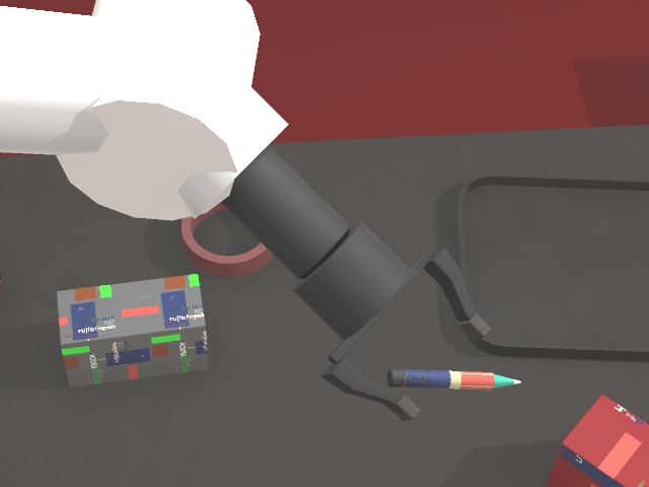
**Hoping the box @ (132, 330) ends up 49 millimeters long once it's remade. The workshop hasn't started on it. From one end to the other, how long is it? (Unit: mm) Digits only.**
128

